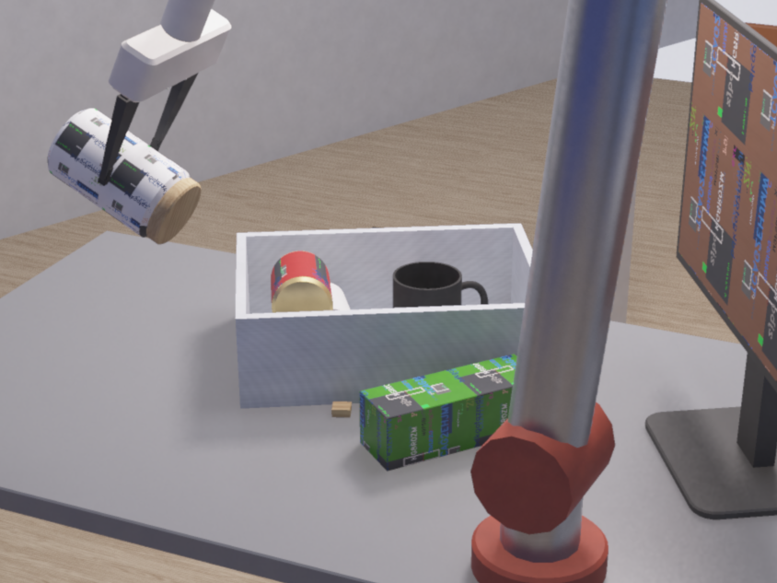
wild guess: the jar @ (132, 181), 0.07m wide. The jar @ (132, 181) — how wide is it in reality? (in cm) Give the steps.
Distance ≈ 151.7 cm
Endpoints: (101, 208), (145, 144)
Size in pixels = √((145 − 101)² + (208 − 144)²) = 78 px
Focal length ≈ 1480 px
True size = distance × size in pixels ÷ focal length = 151.7 × 78 ÷ 1480 = 8.0 cm
